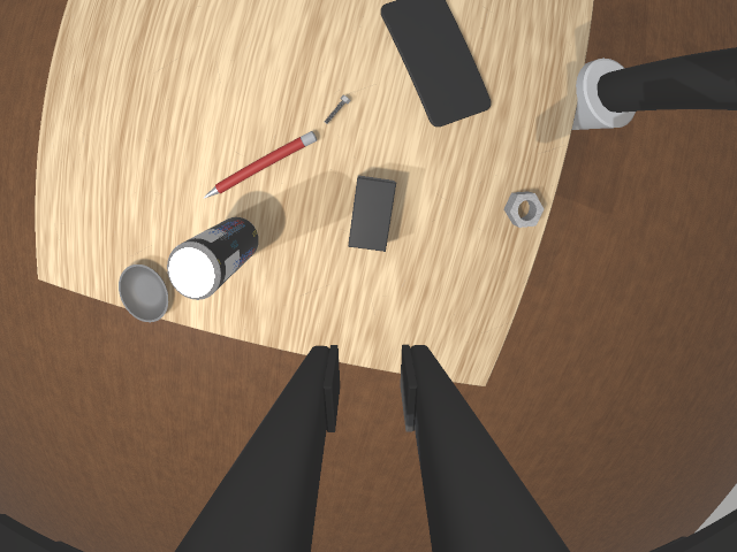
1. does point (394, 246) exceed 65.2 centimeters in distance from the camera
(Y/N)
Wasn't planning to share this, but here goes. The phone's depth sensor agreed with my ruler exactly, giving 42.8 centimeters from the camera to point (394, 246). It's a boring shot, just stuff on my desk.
N
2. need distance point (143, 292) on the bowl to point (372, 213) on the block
32.4 centimeters
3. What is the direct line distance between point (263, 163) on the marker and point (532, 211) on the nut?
31.3 centimeters
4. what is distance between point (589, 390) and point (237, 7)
183.5 centimeters
